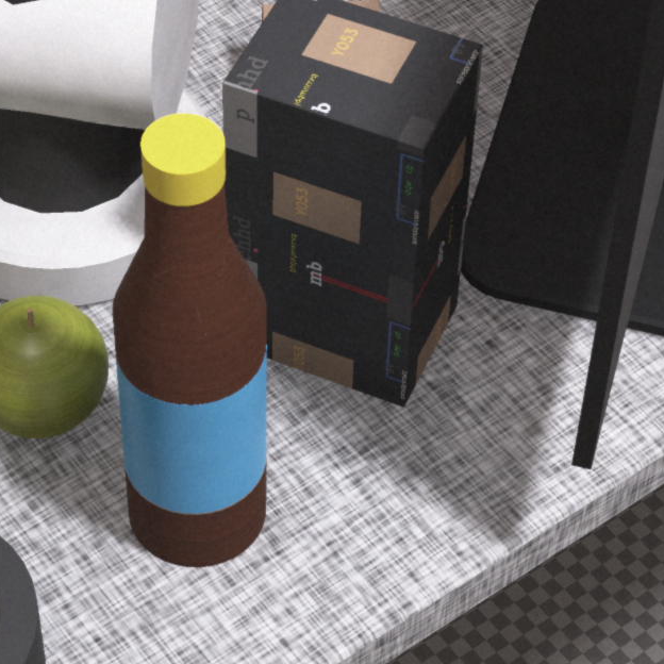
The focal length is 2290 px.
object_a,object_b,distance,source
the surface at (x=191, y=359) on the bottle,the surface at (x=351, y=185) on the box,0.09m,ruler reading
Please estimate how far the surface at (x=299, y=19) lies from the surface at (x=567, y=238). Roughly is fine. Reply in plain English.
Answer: I get 0.16m.
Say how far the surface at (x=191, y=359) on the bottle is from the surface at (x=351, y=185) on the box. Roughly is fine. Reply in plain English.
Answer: I get 0.09m.
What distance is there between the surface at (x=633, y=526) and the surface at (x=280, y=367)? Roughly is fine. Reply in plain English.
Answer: Straight line: 0.7m.
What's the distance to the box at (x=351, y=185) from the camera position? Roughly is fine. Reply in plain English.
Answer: It's 0.73m away.
